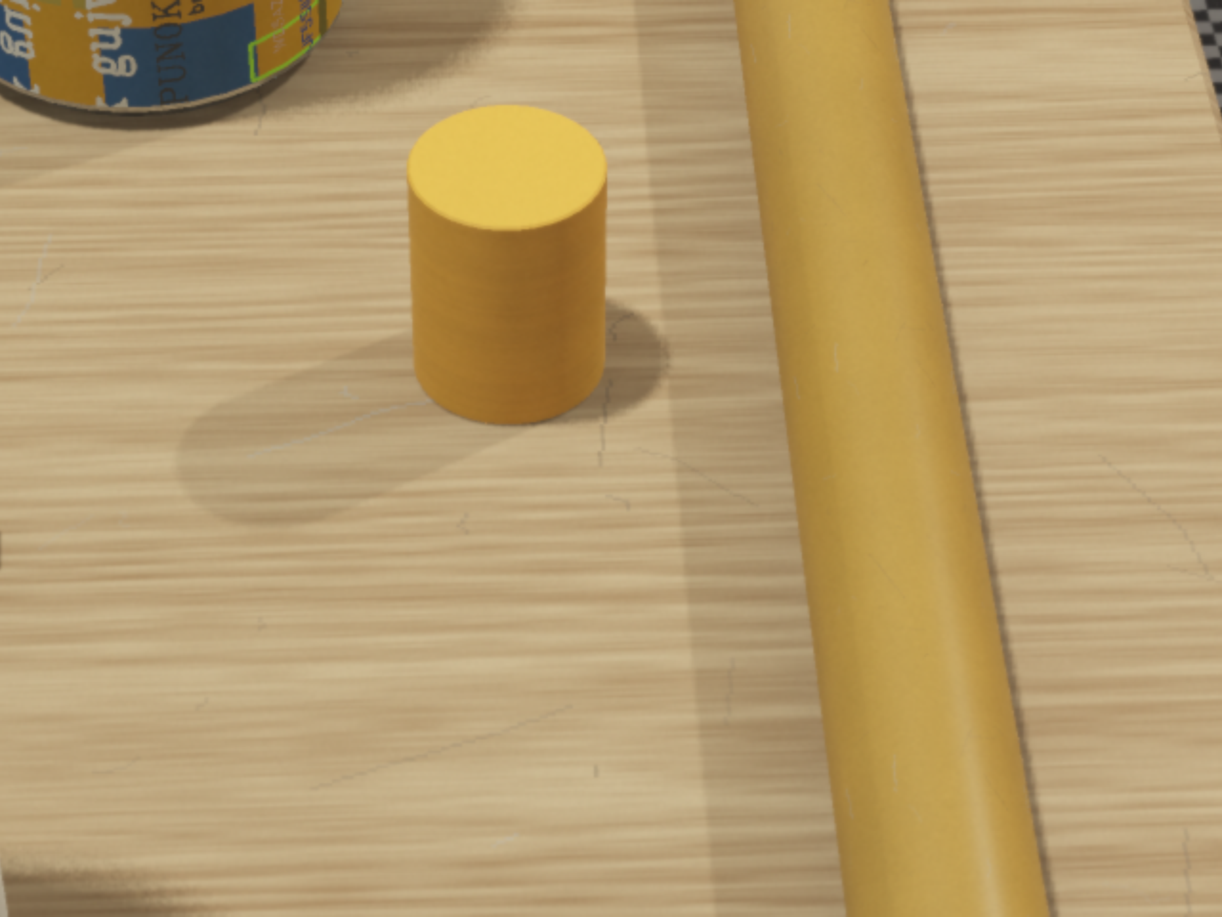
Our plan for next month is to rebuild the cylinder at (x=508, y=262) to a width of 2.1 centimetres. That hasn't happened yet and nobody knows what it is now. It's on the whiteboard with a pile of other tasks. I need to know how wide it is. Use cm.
2.8

